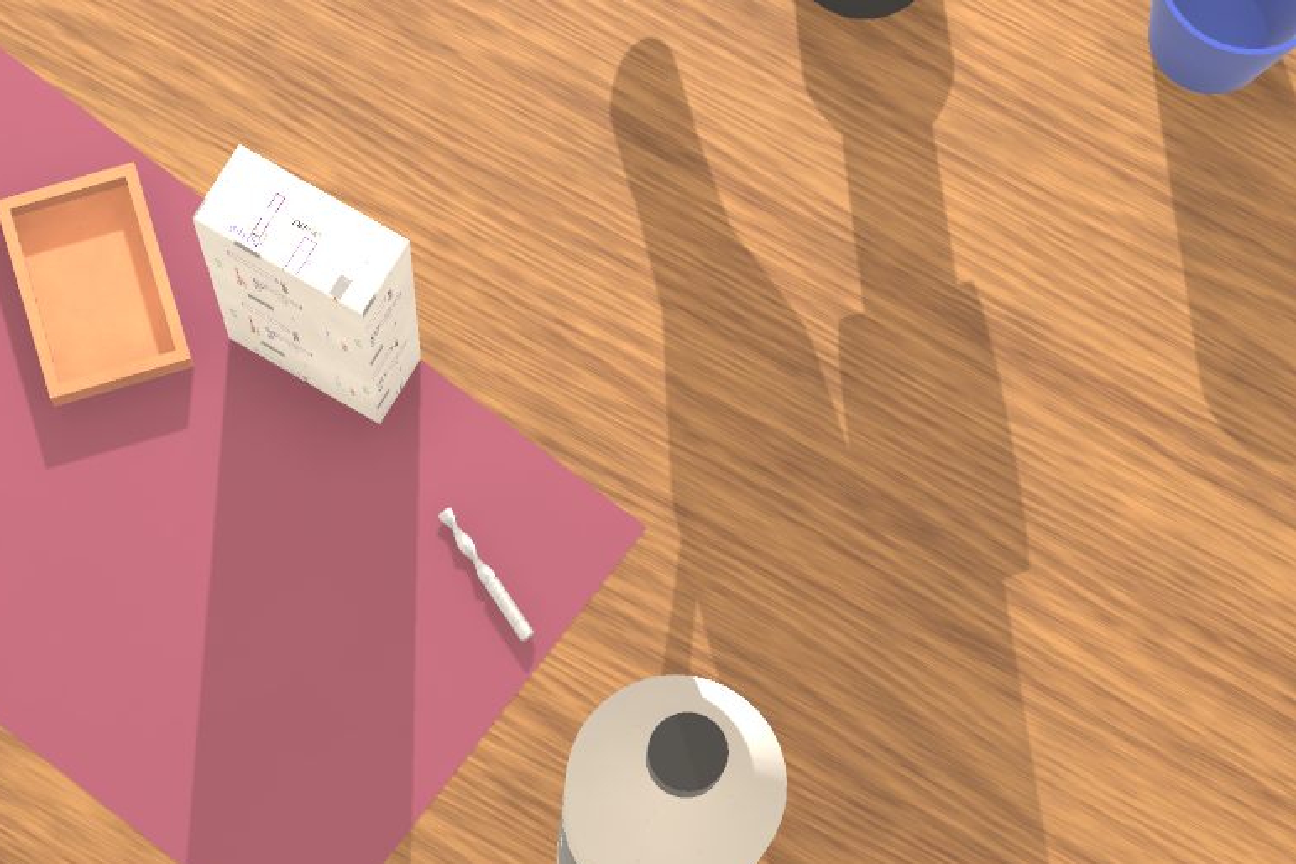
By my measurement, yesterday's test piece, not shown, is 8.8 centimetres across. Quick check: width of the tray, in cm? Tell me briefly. Width-wise, the tray comes in at 7.1cm.
